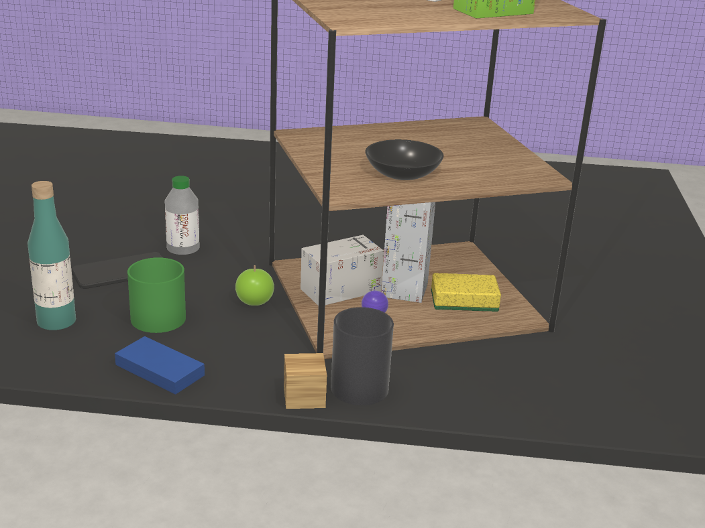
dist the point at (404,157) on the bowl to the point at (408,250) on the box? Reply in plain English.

Between the point at (404,157) on the bowl and the point at (408,250) on the box, the distance is 0.16 m.

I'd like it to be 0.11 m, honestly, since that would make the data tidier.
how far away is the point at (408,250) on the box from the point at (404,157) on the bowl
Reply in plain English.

The direct distance between the point at (404,157) on the bowl and the point at (408,250) on the box works out to 0.16 m.

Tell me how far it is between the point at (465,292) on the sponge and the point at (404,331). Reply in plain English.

Going straight from the point at (465,292) on the sponge to the point at (404,331) covers 0.13 m.

